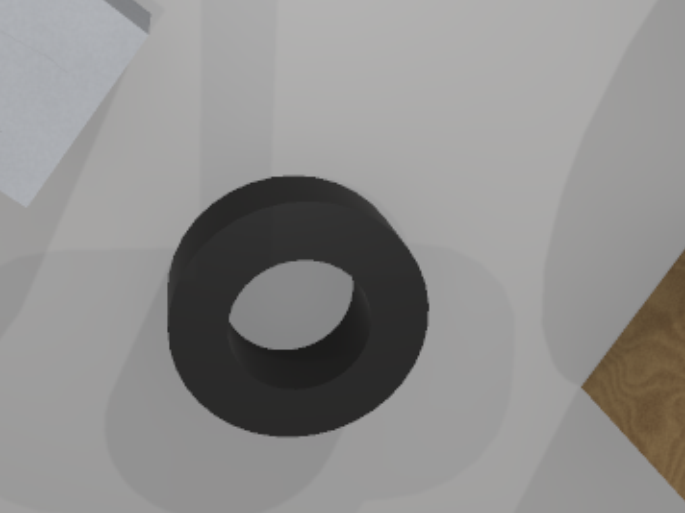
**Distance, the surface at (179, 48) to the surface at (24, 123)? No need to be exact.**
~5 centimeters

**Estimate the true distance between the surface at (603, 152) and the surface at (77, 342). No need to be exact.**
~13 centimeters

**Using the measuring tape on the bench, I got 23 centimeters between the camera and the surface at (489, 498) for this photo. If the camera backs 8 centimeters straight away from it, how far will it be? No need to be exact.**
31 centimeters

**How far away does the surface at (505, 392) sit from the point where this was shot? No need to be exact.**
~22 centimeters

